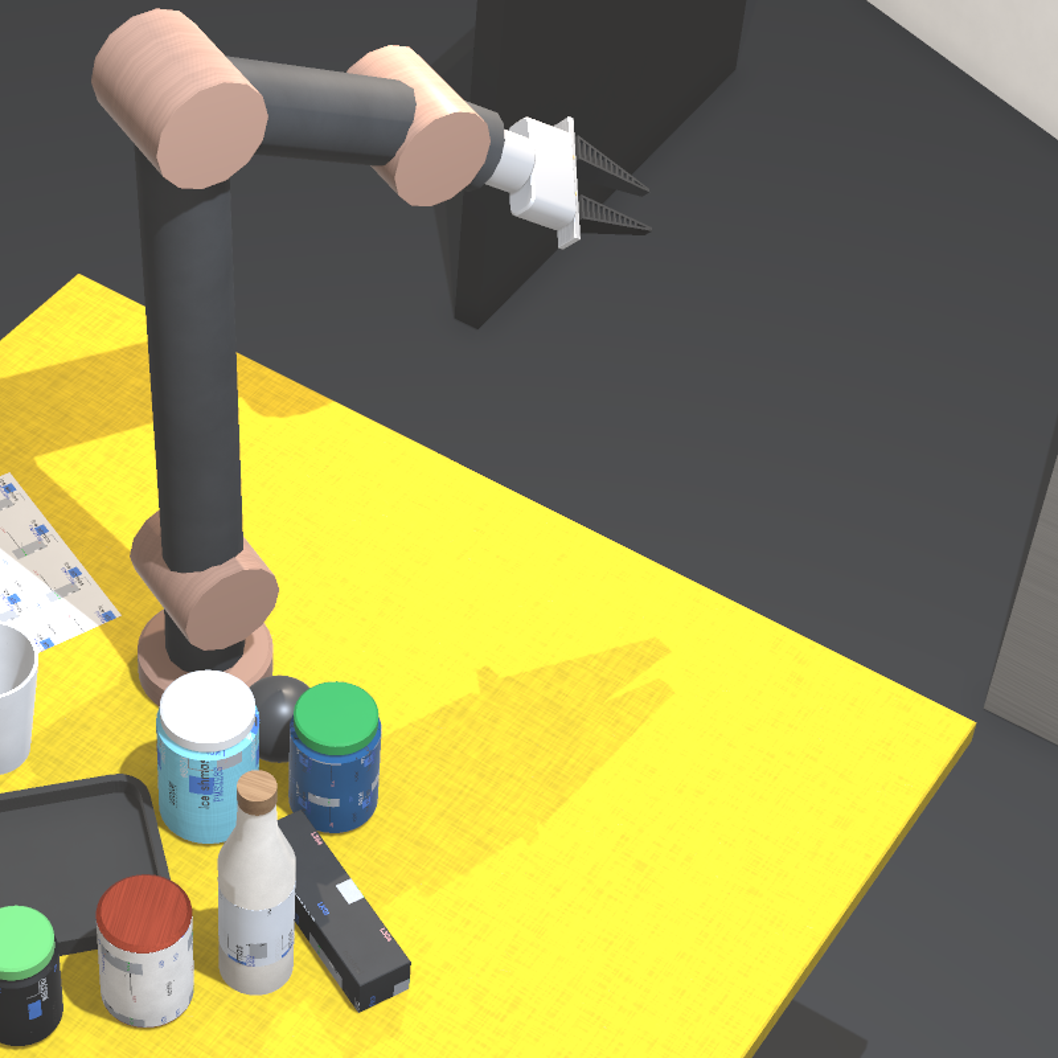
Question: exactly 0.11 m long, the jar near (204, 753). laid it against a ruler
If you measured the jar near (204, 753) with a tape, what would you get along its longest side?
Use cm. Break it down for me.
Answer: Real span = 11.0 cm (from the question)
There's nothing to calculate: the length is 11.0 cm.
